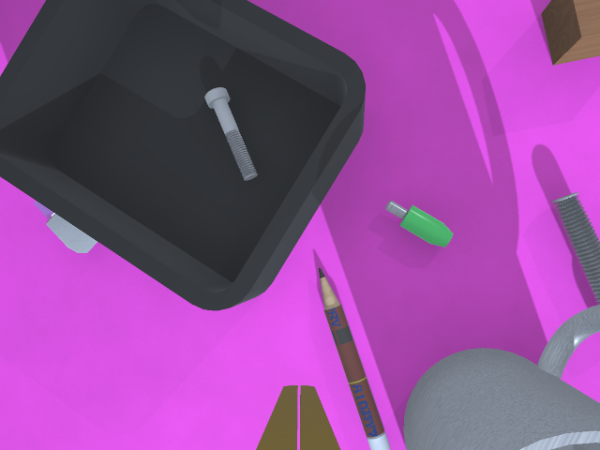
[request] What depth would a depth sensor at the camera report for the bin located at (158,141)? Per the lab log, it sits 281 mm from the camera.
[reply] 281 mm
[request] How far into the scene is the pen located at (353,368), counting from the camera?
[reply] around 251 mm
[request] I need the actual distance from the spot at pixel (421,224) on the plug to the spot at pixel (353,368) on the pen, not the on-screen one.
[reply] around 86 mm
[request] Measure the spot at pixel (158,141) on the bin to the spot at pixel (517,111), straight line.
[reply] around 210 mm
